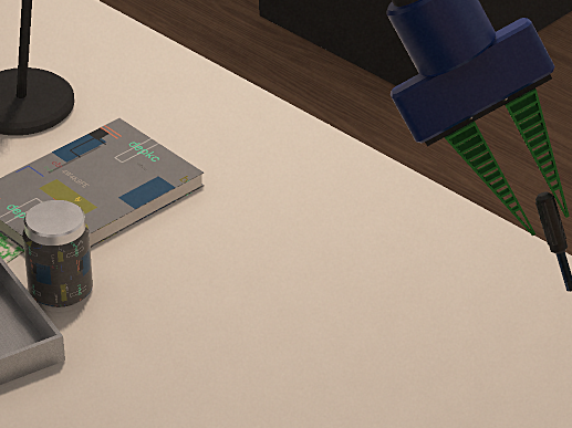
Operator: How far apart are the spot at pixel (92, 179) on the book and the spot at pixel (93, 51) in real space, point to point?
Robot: approx. 0.3 m
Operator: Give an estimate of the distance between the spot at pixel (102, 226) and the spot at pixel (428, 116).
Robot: approx. 0.58 m
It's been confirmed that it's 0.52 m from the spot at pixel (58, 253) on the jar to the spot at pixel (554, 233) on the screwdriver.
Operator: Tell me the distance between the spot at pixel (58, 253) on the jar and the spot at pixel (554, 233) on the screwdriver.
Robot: 0.52 m
